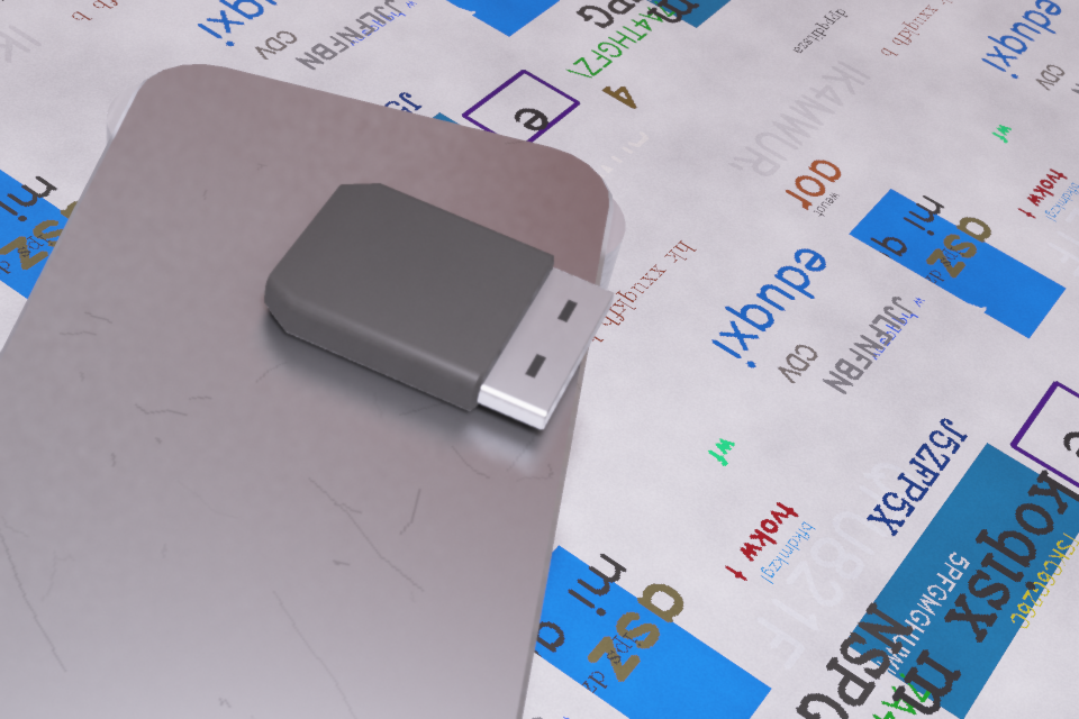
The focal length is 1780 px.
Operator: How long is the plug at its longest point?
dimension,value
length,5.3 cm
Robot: 5.3 cm.
